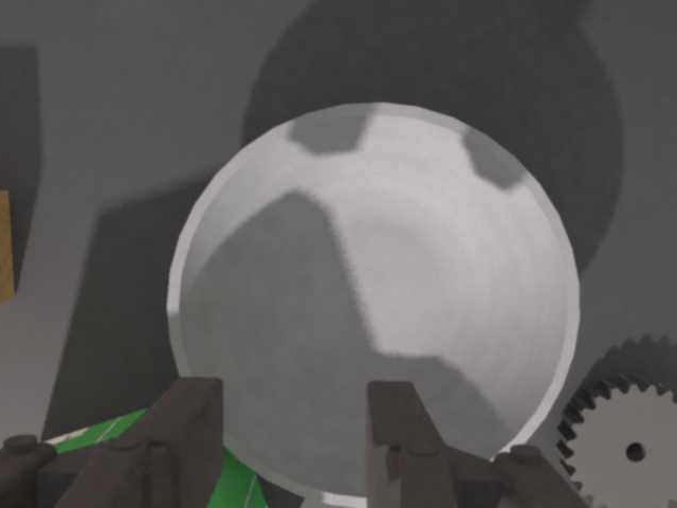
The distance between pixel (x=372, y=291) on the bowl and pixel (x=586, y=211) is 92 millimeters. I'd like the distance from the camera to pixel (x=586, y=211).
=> 268 millimeters.
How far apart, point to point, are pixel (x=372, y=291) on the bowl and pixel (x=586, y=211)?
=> Straight line: 92 millimeters.
